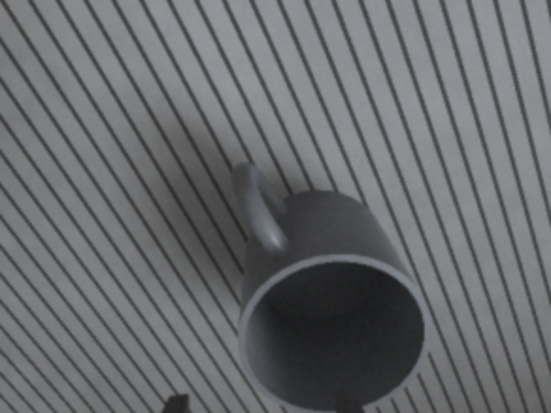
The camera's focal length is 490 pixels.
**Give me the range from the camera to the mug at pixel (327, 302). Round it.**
The camera sees the mug at pixel (327, 302) at a depth of 28 cm.

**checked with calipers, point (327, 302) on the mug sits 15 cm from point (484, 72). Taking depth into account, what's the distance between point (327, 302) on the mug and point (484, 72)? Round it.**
The 3D distance between point (327, 302) on the mug and point (484, 72) comes to 15 cm.

